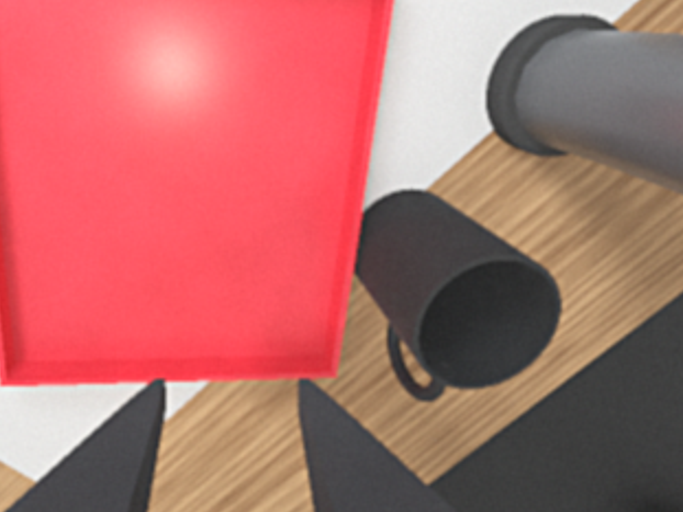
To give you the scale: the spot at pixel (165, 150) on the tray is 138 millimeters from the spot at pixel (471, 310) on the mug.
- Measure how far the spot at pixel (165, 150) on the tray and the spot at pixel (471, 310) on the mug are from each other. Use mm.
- 138 millimeters.
